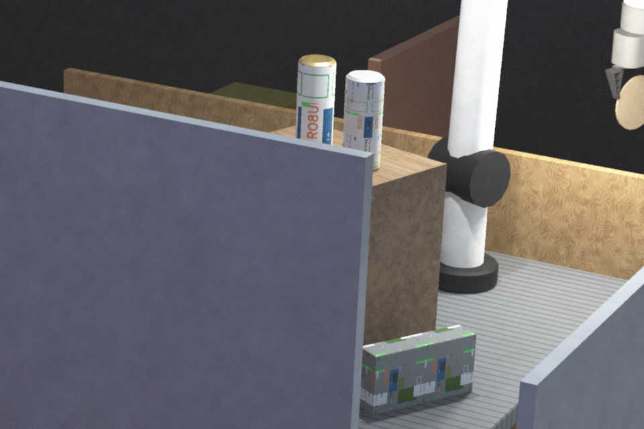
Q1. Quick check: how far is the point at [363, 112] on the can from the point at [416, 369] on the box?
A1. ~1.2 ft

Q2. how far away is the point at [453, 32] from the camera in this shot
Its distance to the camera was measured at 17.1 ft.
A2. That's 17.1 ft.

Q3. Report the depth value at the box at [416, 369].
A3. The depth is 9.5 ft.

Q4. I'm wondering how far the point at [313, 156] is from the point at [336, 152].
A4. Straight line: 0.1 ft.

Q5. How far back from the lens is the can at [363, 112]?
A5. 9.6 ft from the camera.

